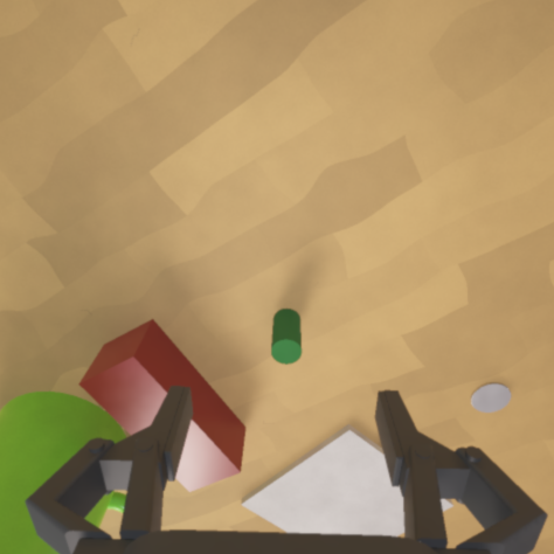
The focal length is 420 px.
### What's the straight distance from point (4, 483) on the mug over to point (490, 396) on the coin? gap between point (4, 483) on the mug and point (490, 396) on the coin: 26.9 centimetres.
Based on your figure, 26.9 centimetres.

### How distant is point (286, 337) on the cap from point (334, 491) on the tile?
I get 15.3 centimetres.

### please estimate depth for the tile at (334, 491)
The camera is 29.6 centimetres from the tile at (334, 491).

